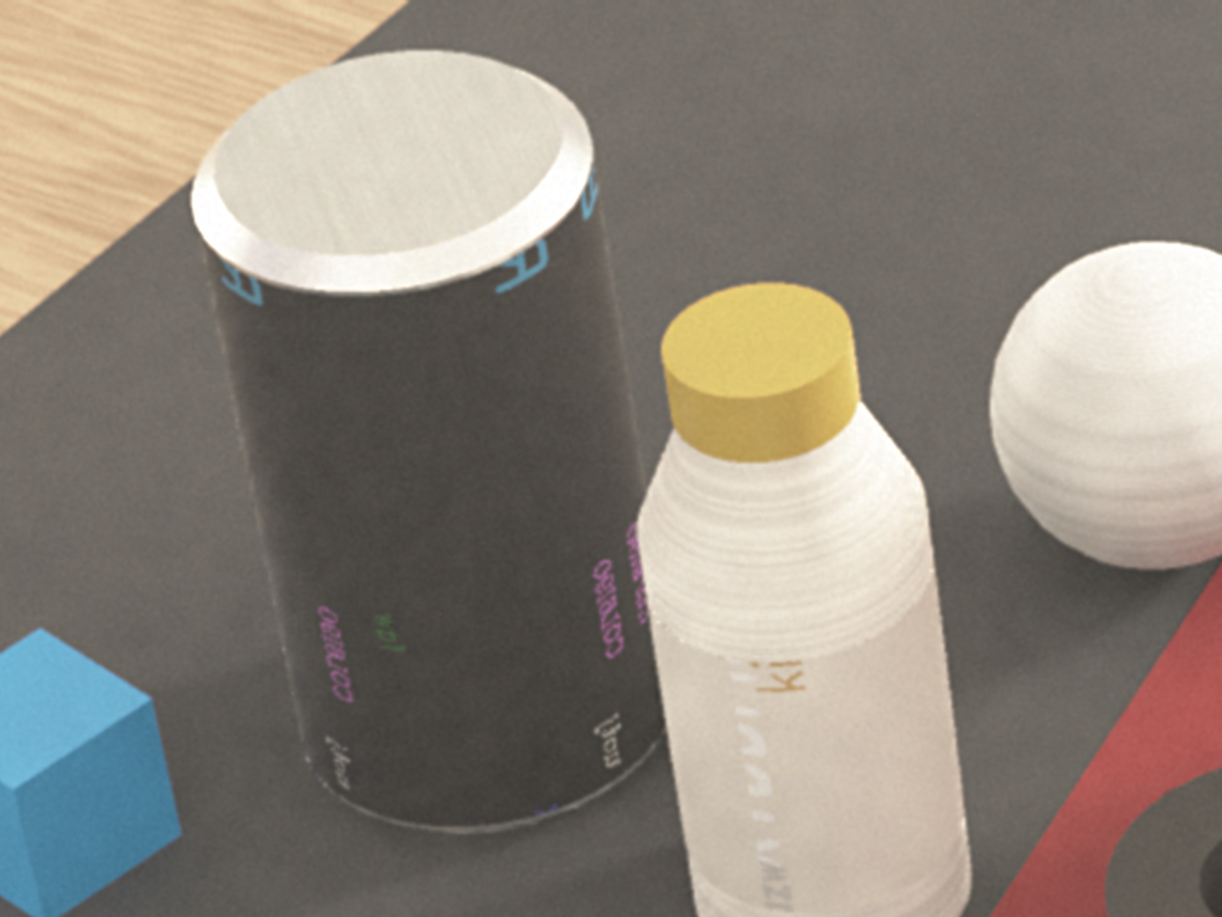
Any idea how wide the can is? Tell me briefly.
The width of the can is 6.5 cm.
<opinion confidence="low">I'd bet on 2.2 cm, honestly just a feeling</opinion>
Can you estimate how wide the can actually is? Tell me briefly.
For the can, the width is 6.5 cm.
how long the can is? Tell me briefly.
Along its longest axis, the can measures 13.3 cm.
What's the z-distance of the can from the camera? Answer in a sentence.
The distance between the lens and the can is 112 cm.
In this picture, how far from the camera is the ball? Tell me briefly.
The depth at the ball is 117.2 cm.
